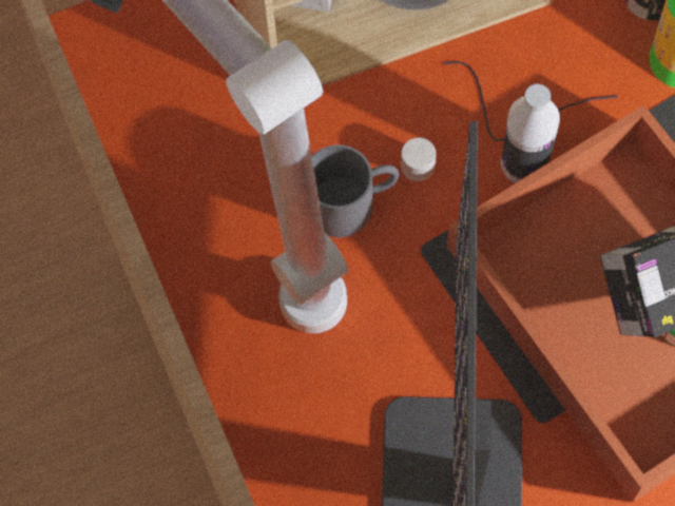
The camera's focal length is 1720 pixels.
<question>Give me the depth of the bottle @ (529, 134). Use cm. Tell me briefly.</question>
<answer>Estimated at 211cm.</answer>
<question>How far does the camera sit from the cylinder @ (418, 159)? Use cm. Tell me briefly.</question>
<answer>Looks like 222cm.</answer>
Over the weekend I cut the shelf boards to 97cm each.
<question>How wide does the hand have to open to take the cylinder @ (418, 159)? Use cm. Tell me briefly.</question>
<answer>4cm, roughly.</answer>
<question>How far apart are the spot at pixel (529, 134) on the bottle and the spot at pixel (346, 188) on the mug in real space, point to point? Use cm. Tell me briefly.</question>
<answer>I get 27cm.</answer>
